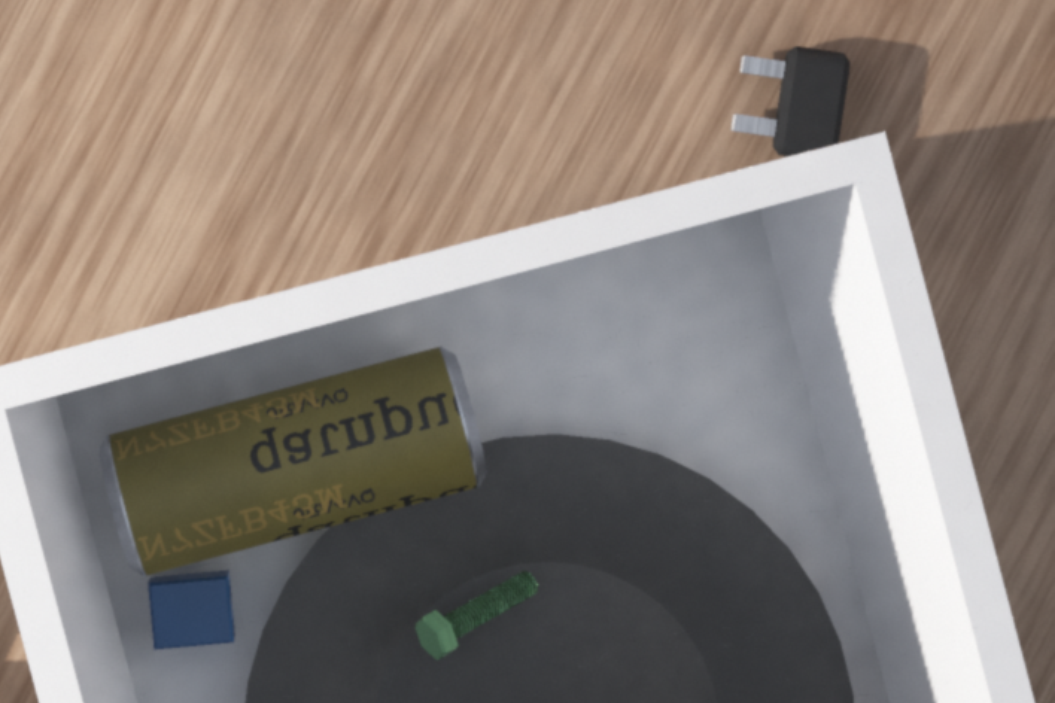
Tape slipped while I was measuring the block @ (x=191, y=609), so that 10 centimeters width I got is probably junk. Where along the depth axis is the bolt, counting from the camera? 123 centimeters
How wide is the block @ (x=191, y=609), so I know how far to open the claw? 3 centimeters
